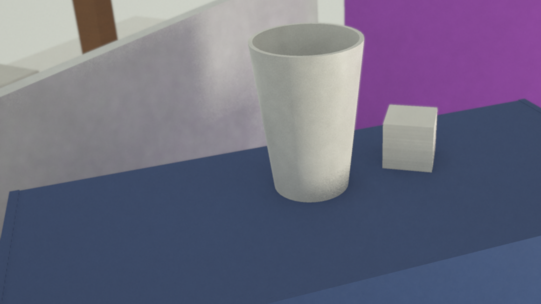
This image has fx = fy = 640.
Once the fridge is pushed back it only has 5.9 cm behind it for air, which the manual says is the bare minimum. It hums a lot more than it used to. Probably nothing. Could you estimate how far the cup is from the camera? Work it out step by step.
Actual size: about 6.5 cm
Edge pixels: (262, 120), (357, 102)
Size in pixels = sqrt((357 - 262)^2 + (120 - 102)^2) = 97 px
Depth = focal length * actual size / size in pixels = 640 * 6.5 / 97 = 42.9 cm
